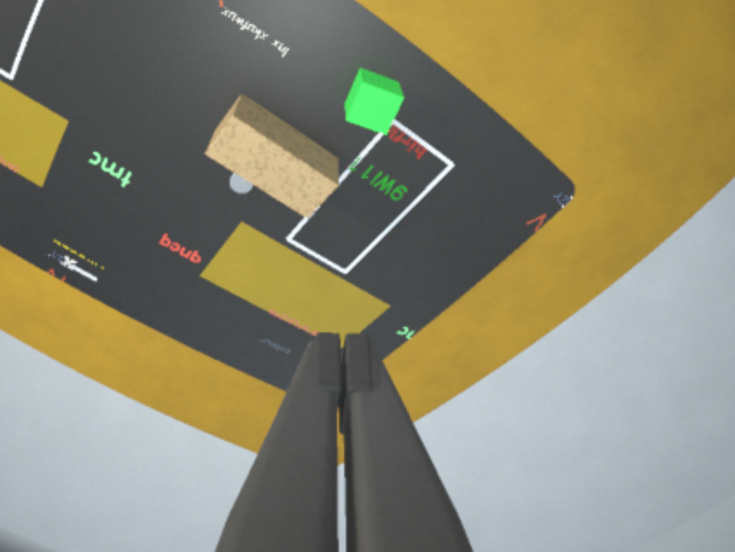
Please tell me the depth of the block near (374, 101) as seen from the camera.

326 mm.

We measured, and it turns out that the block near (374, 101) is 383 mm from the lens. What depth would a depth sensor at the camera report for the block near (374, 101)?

383 mm.

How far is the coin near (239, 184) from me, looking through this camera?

462 mm.

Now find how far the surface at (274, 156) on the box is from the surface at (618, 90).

313 mm.

